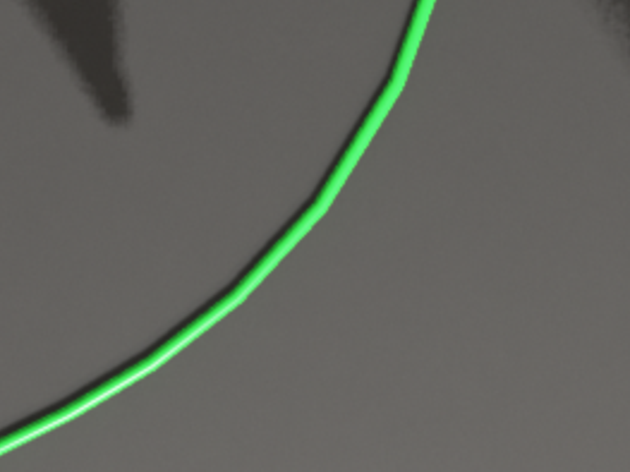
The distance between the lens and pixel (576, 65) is 0.27 meters.
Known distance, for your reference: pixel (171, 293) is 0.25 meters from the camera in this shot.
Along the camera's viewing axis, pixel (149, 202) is 0.24 meters out.
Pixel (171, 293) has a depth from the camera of 0.25 meters.
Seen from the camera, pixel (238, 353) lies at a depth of 0.26 meters.
